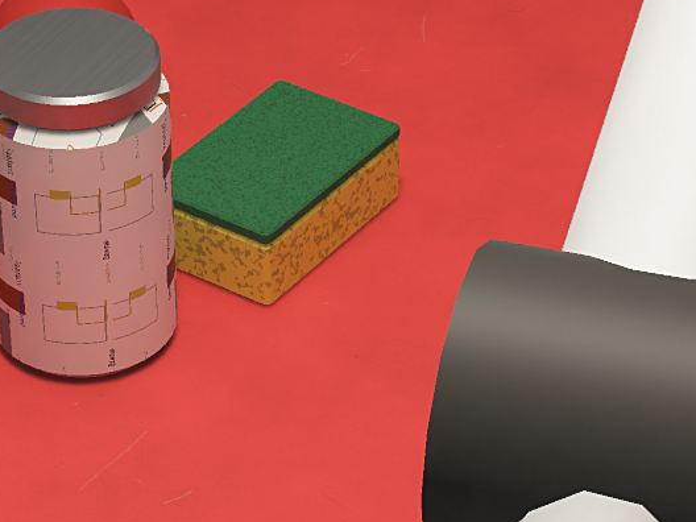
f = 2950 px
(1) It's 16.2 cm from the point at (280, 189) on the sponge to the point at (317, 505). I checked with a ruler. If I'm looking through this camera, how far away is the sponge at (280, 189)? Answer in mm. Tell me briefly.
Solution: 1229 millimetres from the camera.
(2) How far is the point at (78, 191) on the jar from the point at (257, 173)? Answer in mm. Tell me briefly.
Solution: Straight line: 129 millimetres.
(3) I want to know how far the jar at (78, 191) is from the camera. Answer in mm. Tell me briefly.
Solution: The camera is 1127 millimetres from the jar at (78, 191).
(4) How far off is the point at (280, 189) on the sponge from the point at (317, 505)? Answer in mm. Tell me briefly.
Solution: I'll go with the given 162 millimetres.
